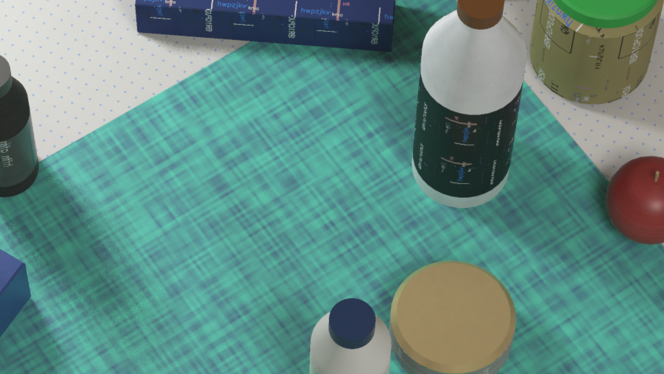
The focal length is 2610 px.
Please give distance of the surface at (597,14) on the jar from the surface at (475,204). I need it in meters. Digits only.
0.16

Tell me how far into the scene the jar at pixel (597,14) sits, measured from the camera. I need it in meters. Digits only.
1.79

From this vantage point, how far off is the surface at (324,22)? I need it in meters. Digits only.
1.87

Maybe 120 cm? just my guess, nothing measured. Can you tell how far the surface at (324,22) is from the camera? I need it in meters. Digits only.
1.87

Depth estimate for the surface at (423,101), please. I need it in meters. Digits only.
1.76

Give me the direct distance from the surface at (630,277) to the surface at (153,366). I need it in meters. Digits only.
0.34

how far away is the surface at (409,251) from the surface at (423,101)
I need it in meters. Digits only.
0.12

